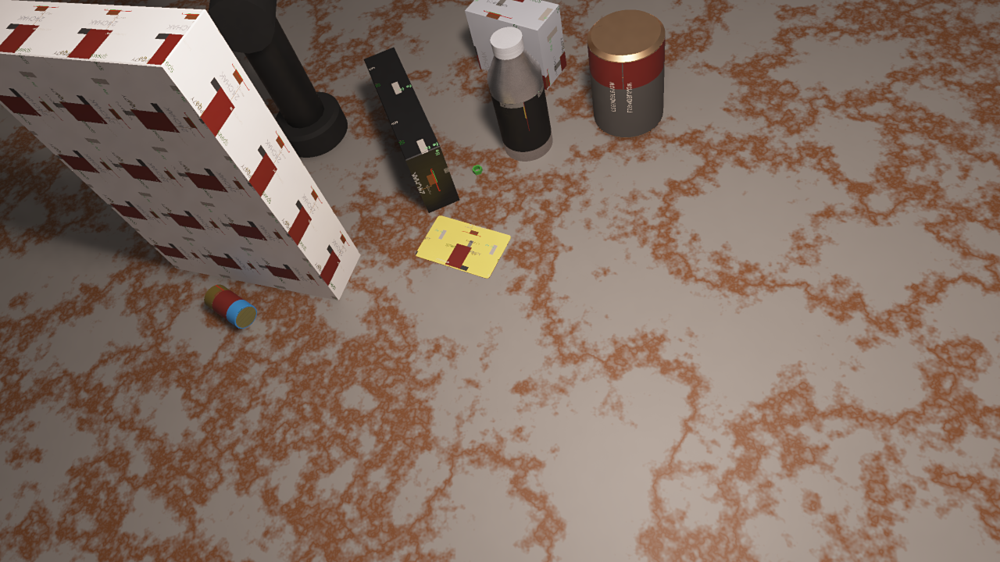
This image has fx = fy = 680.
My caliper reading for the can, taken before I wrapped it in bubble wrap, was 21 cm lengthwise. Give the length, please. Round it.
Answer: 21 cm
